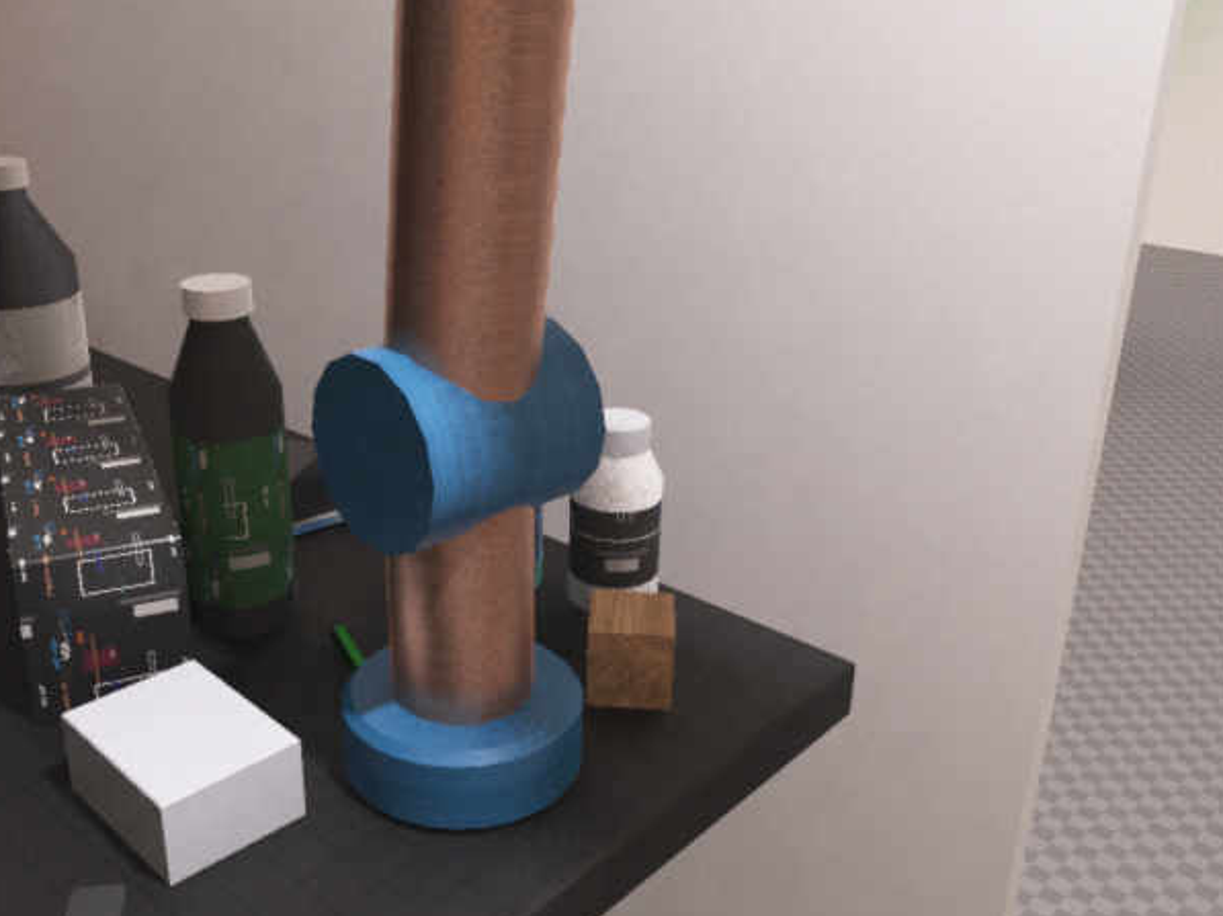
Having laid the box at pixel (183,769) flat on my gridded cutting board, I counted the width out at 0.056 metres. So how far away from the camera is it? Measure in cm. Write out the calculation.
Physical span: about 5.6 cm (your figure)
Edge pixels: (96, 811), (270, 718)
Apparent span = sqrt((270 - 96)^2 + (811 - 718)^2) = 197 px
Focal length: about 1300 px
Distance from the camera = focal length * physical span / apparent span = 1300 * 5.6 / 197 = 37.0 cm
